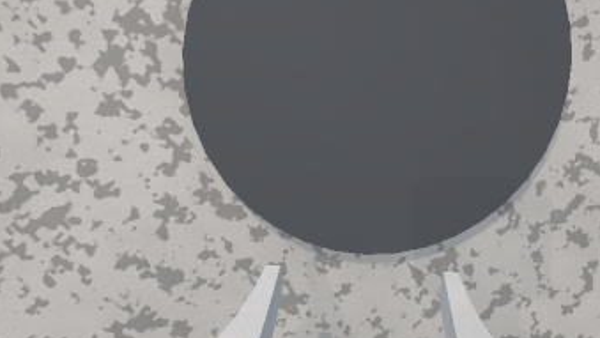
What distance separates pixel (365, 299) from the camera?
0.159 m

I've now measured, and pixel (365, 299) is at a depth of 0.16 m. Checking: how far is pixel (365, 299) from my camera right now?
0.16 m

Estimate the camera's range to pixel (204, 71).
0.134 m

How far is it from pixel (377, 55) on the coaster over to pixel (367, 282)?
0.068 m

